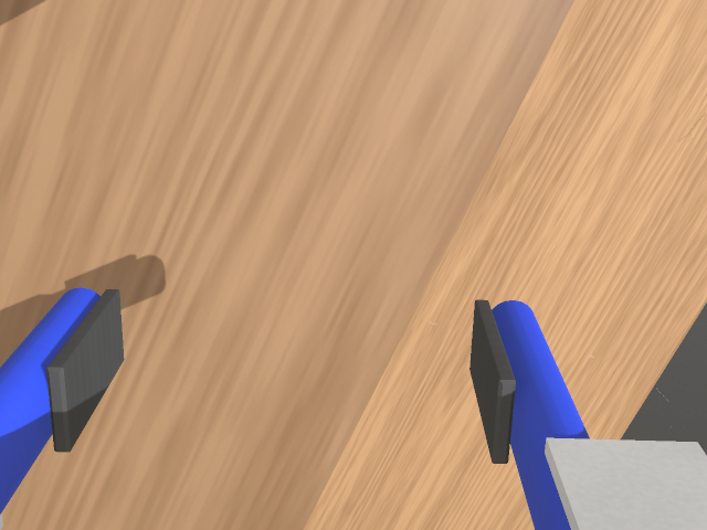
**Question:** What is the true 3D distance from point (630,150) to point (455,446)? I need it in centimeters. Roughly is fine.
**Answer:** Approximately 12 centimetres

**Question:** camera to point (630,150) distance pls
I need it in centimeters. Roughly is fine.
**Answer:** Approximately 29 centimetres

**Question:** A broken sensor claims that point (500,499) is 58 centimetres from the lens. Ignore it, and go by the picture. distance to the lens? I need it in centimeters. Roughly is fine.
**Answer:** Approximately 33 centimetres

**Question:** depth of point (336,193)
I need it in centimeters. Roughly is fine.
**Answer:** Approximately 29 centimetres

